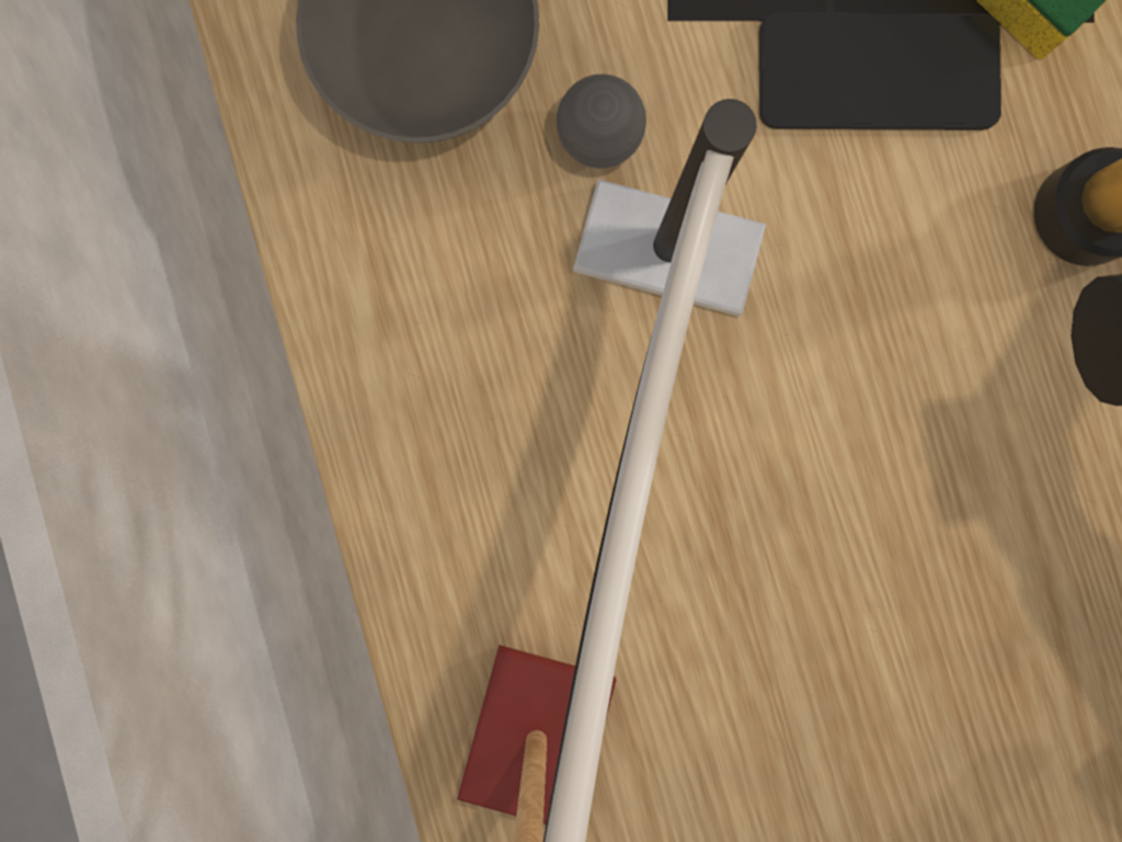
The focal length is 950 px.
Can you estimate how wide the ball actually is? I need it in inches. 2.1
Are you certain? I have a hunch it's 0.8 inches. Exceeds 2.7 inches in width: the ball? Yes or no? No
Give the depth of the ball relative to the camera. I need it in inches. 22.5
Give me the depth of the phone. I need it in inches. 24.4
